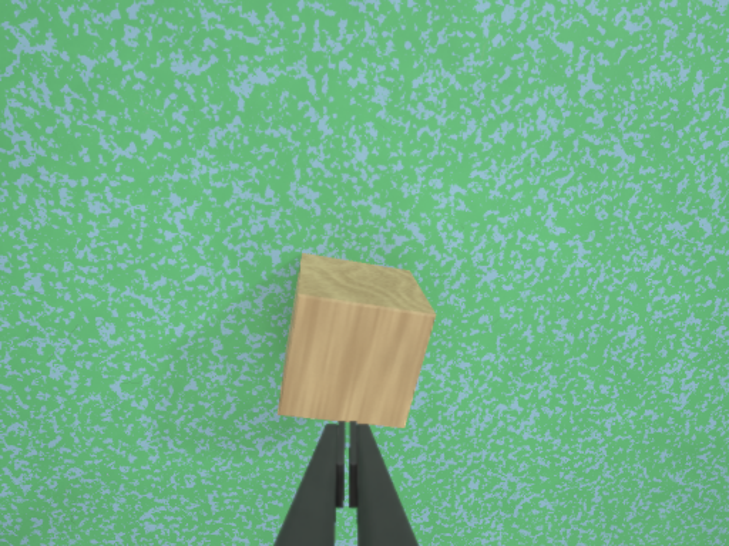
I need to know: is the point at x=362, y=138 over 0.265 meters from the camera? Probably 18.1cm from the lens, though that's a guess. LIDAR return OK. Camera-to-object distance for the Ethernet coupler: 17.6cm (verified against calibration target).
no

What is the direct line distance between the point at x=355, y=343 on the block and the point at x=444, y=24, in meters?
about 0.114 meters

